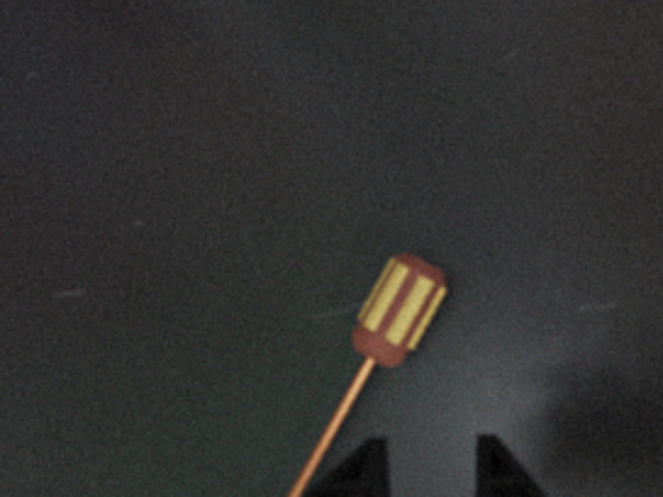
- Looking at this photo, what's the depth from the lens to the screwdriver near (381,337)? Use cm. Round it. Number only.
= 28
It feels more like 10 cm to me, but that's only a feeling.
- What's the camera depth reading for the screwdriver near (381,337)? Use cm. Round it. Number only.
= 28
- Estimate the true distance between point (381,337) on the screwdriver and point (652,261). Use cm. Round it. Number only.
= 10
